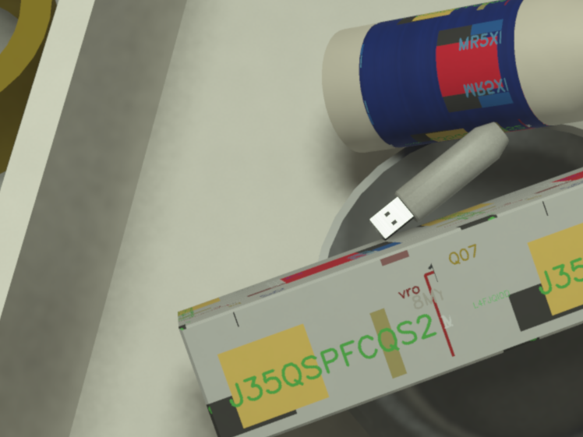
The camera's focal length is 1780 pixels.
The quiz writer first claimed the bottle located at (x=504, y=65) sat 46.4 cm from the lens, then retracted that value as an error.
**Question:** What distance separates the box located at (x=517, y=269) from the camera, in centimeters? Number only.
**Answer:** 50

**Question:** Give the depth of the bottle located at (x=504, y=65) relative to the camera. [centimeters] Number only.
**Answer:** 57.7

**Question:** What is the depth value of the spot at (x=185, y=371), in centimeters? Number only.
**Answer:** 62.8

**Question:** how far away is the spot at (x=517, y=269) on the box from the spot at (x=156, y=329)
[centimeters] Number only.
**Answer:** 17.8

